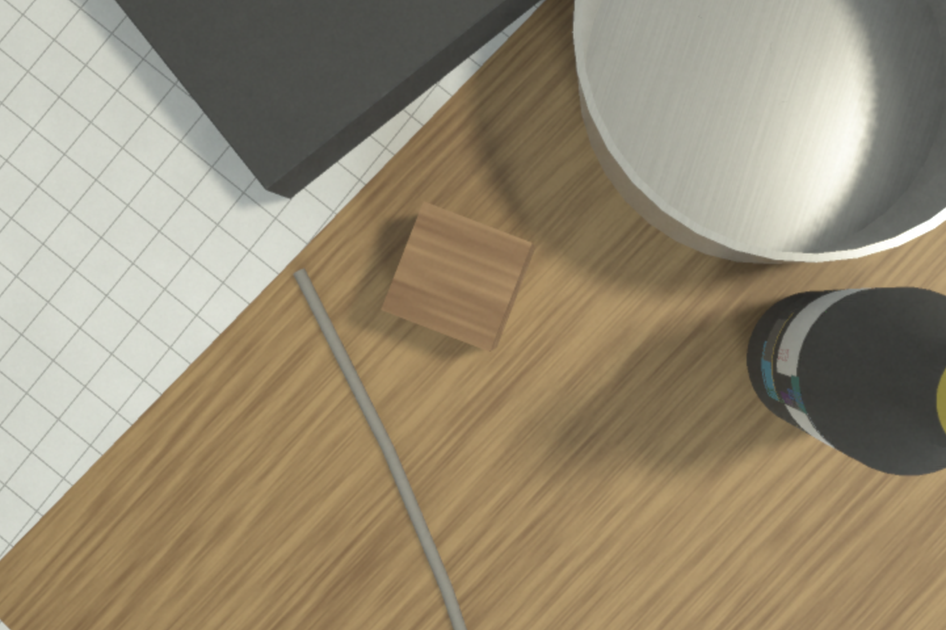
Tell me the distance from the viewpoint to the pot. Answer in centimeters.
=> 50.7
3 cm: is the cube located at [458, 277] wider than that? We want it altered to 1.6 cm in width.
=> yes
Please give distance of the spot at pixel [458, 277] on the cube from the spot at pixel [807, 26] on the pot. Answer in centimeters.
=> 19.1
